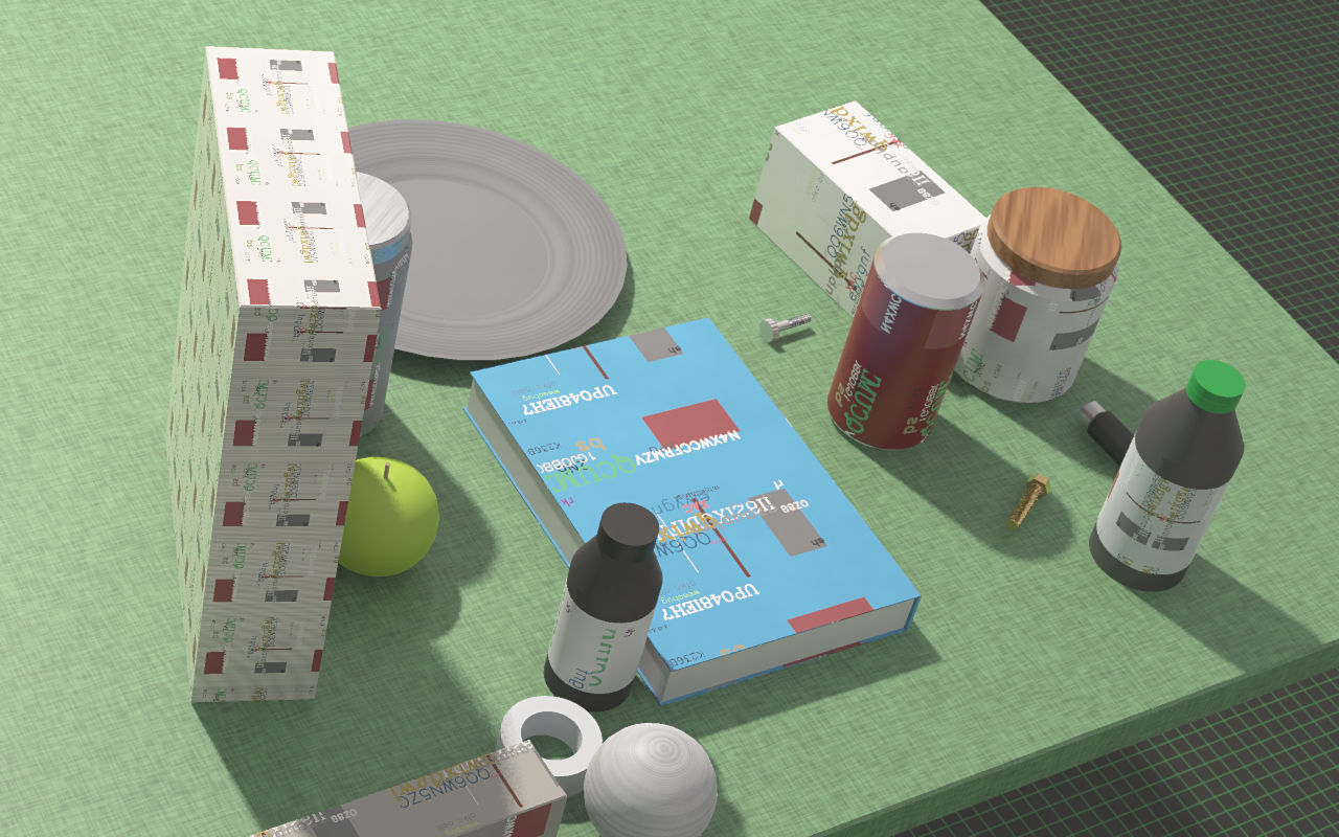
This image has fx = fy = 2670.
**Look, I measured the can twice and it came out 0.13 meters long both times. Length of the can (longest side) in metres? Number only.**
0.13

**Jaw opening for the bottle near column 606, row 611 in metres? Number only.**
0.05

